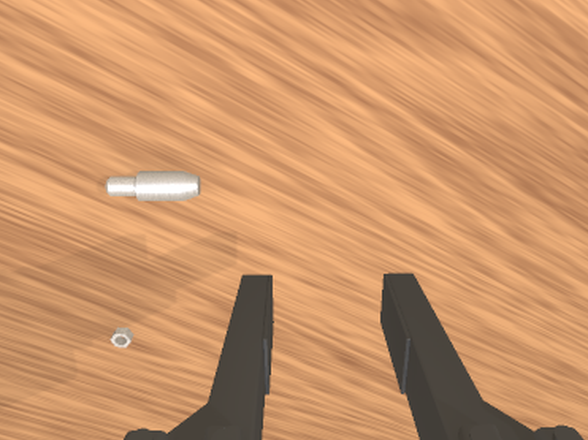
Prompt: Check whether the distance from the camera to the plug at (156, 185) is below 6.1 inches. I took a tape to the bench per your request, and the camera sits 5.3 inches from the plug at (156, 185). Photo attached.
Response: Yep.

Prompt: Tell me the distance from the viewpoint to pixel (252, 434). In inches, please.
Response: 2.5 inches.

